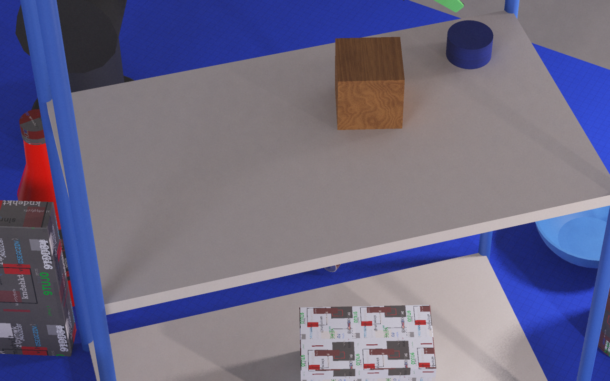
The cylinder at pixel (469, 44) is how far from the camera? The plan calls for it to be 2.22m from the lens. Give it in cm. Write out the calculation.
True size ≈ 3.8 cm
Endpoints: (446, 42), (492, 47)
Size in the image = √((492 - 446)² + (47 - 42)²) = 46 px
Focal length ≈ 1540 px
Depth = focal length × true size / size in the image = 1540 × 3.8 / 46 = 127.2 cm
